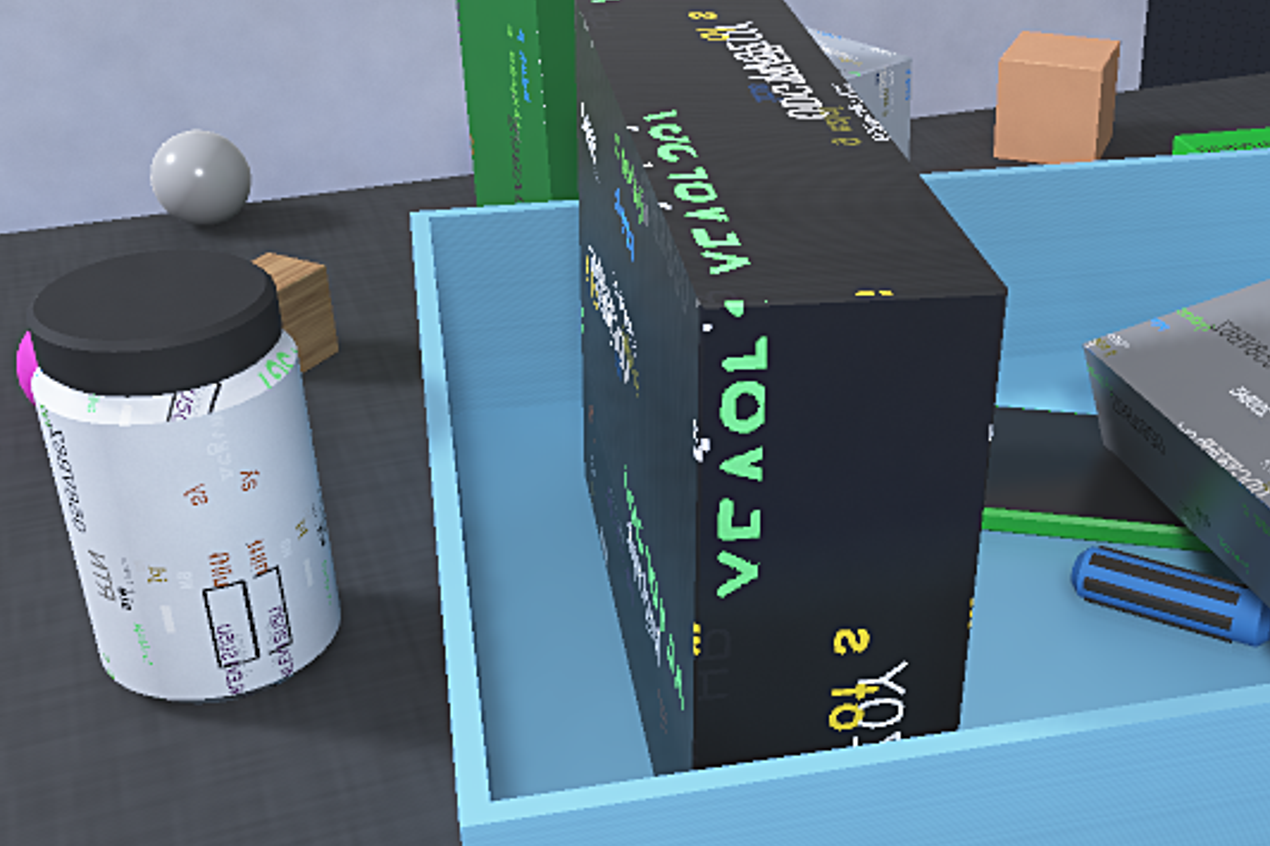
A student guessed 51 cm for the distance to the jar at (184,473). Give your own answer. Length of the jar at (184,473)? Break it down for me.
Distance ≈ 44.9 cm
Edges: (145, 254), (220, 701)
Span in pixels = √((220 − 145)² + (701 − 254)²) = 453 px
Focal length ≈ 1740 px
True span = distance × span in pixels / focal length = 44.9 × 453 / 1740 = 11.7 cm
